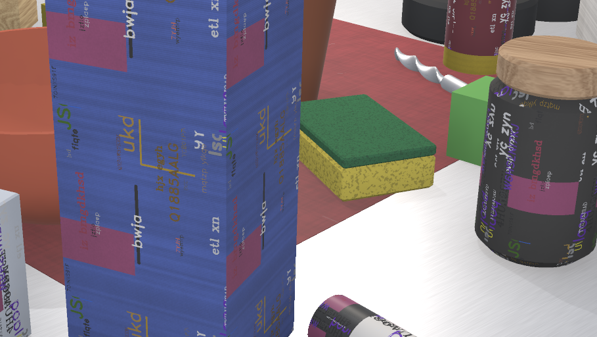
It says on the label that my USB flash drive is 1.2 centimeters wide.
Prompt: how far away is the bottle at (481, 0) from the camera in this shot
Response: Approximately 75.2 centimeters.

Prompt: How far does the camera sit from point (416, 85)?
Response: Approximately 75 centimeters.

